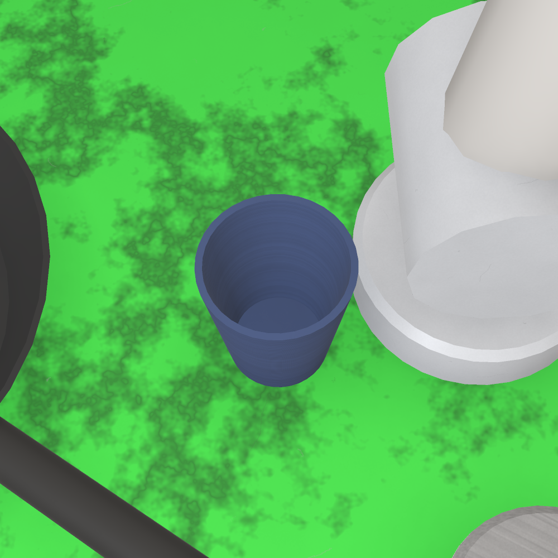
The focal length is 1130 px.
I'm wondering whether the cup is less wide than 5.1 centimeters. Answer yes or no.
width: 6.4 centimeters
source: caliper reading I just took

No

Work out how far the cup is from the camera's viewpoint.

51.5 centimeters

